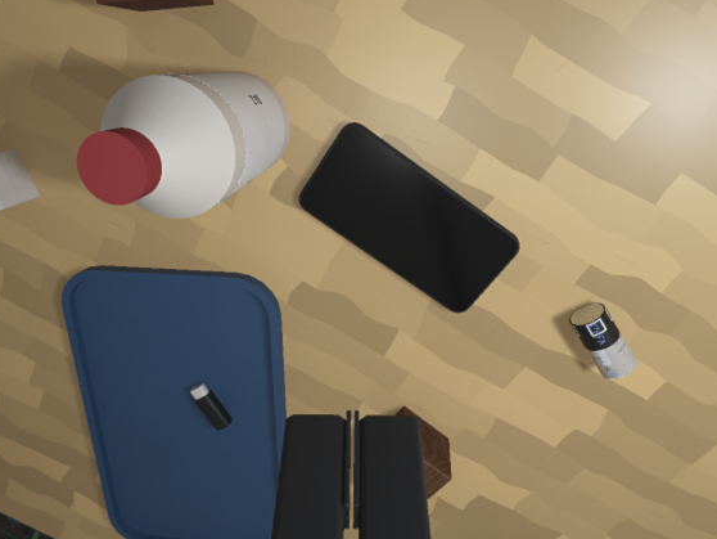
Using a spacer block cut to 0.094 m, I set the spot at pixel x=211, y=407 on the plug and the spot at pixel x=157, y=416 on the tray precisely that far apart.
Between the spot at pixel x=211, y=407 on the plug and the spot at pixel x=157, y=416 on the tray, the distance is 0.094 m.
